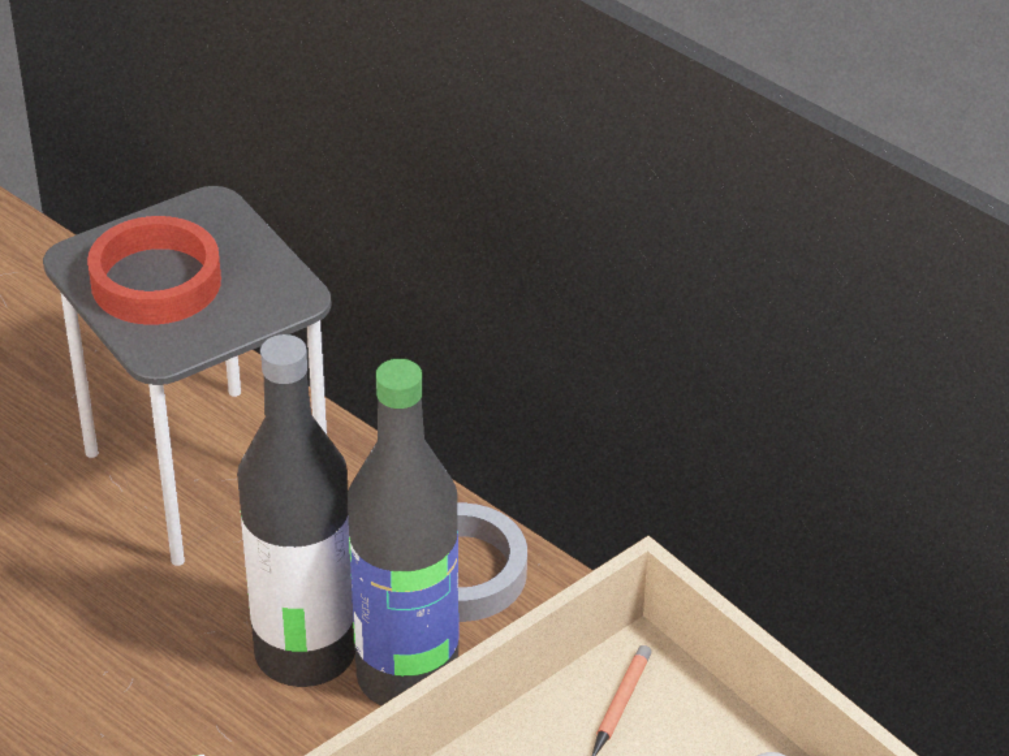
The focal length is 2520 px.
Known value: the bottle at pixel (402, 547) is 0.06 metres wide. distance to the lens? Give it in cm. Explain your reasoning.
True size ≈ 6.0 cm (given)
Opposite edges: (349, 532), (457, 532)
Apparent size = 457 - 349 = 108 px
Depth = focal length × true size / apparent size = 2520 × 6.0 / 108 = 140.0 cm
